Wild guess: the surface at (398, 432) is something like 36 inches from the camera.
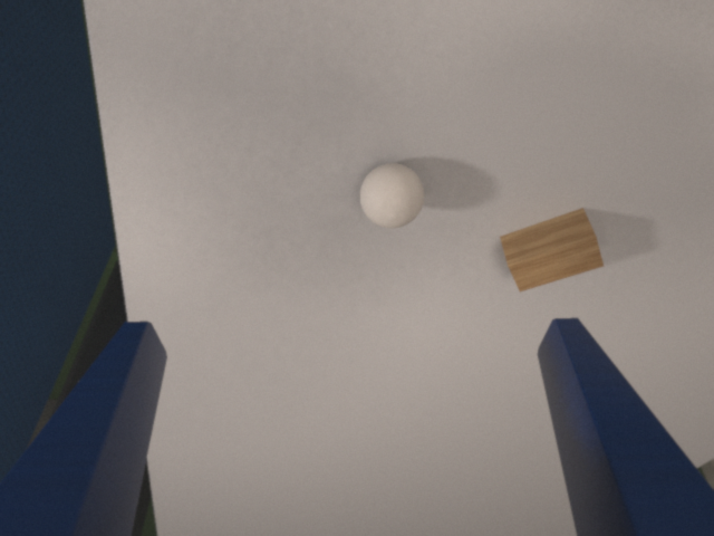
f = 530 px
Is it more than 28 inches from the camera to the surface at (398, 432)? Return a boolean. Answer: False
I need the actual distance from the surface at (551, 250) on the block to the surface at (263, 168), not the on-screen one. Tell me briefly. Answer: 8 inches or so.
